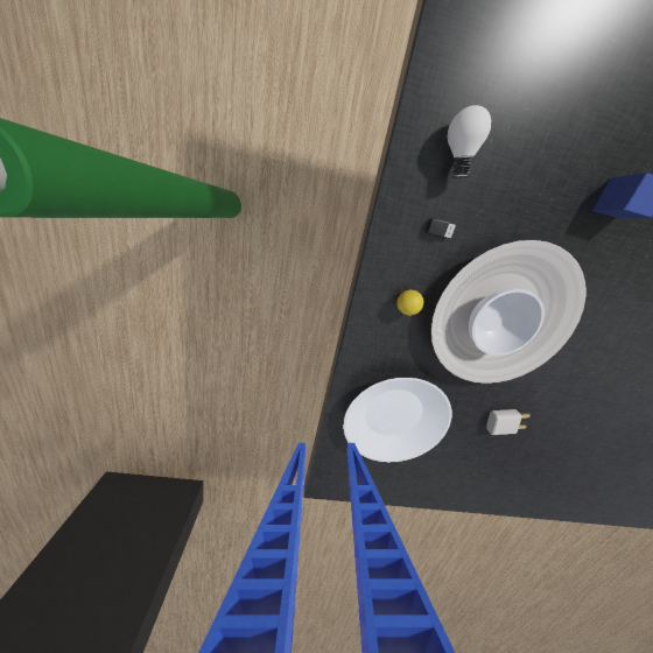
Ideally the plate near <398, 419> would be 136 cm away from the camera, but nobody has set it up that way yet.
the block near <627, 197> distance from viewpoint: 26 cm
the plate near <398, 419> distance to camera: 39 cm
